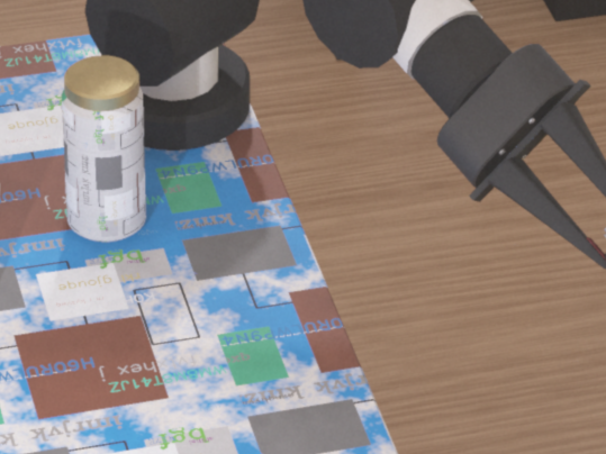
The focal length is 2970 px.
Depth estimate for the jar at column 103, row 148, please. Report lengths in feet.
roughly 7.7 feet
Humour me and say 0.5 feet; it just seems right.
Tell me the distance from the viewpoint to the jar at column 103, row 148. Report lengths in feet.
roughly 7.7 feet
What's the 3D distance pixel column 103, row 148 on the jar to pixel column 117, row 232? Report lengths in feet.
roughly 0.3 feet
